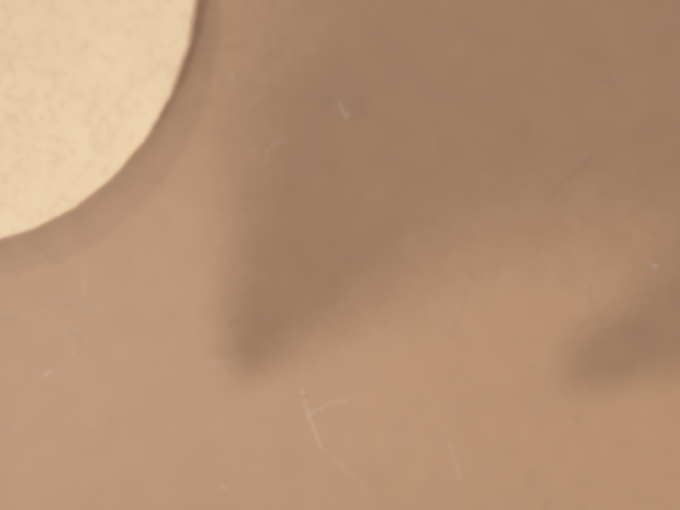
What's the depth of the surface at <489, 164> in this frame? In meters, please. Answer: 0.13 metres
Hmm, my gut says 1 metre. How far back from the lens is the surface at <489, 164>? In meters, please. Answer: 0.13 metres
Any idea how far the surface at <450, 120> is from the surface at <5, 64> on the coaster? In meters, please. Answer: 0.07 metres
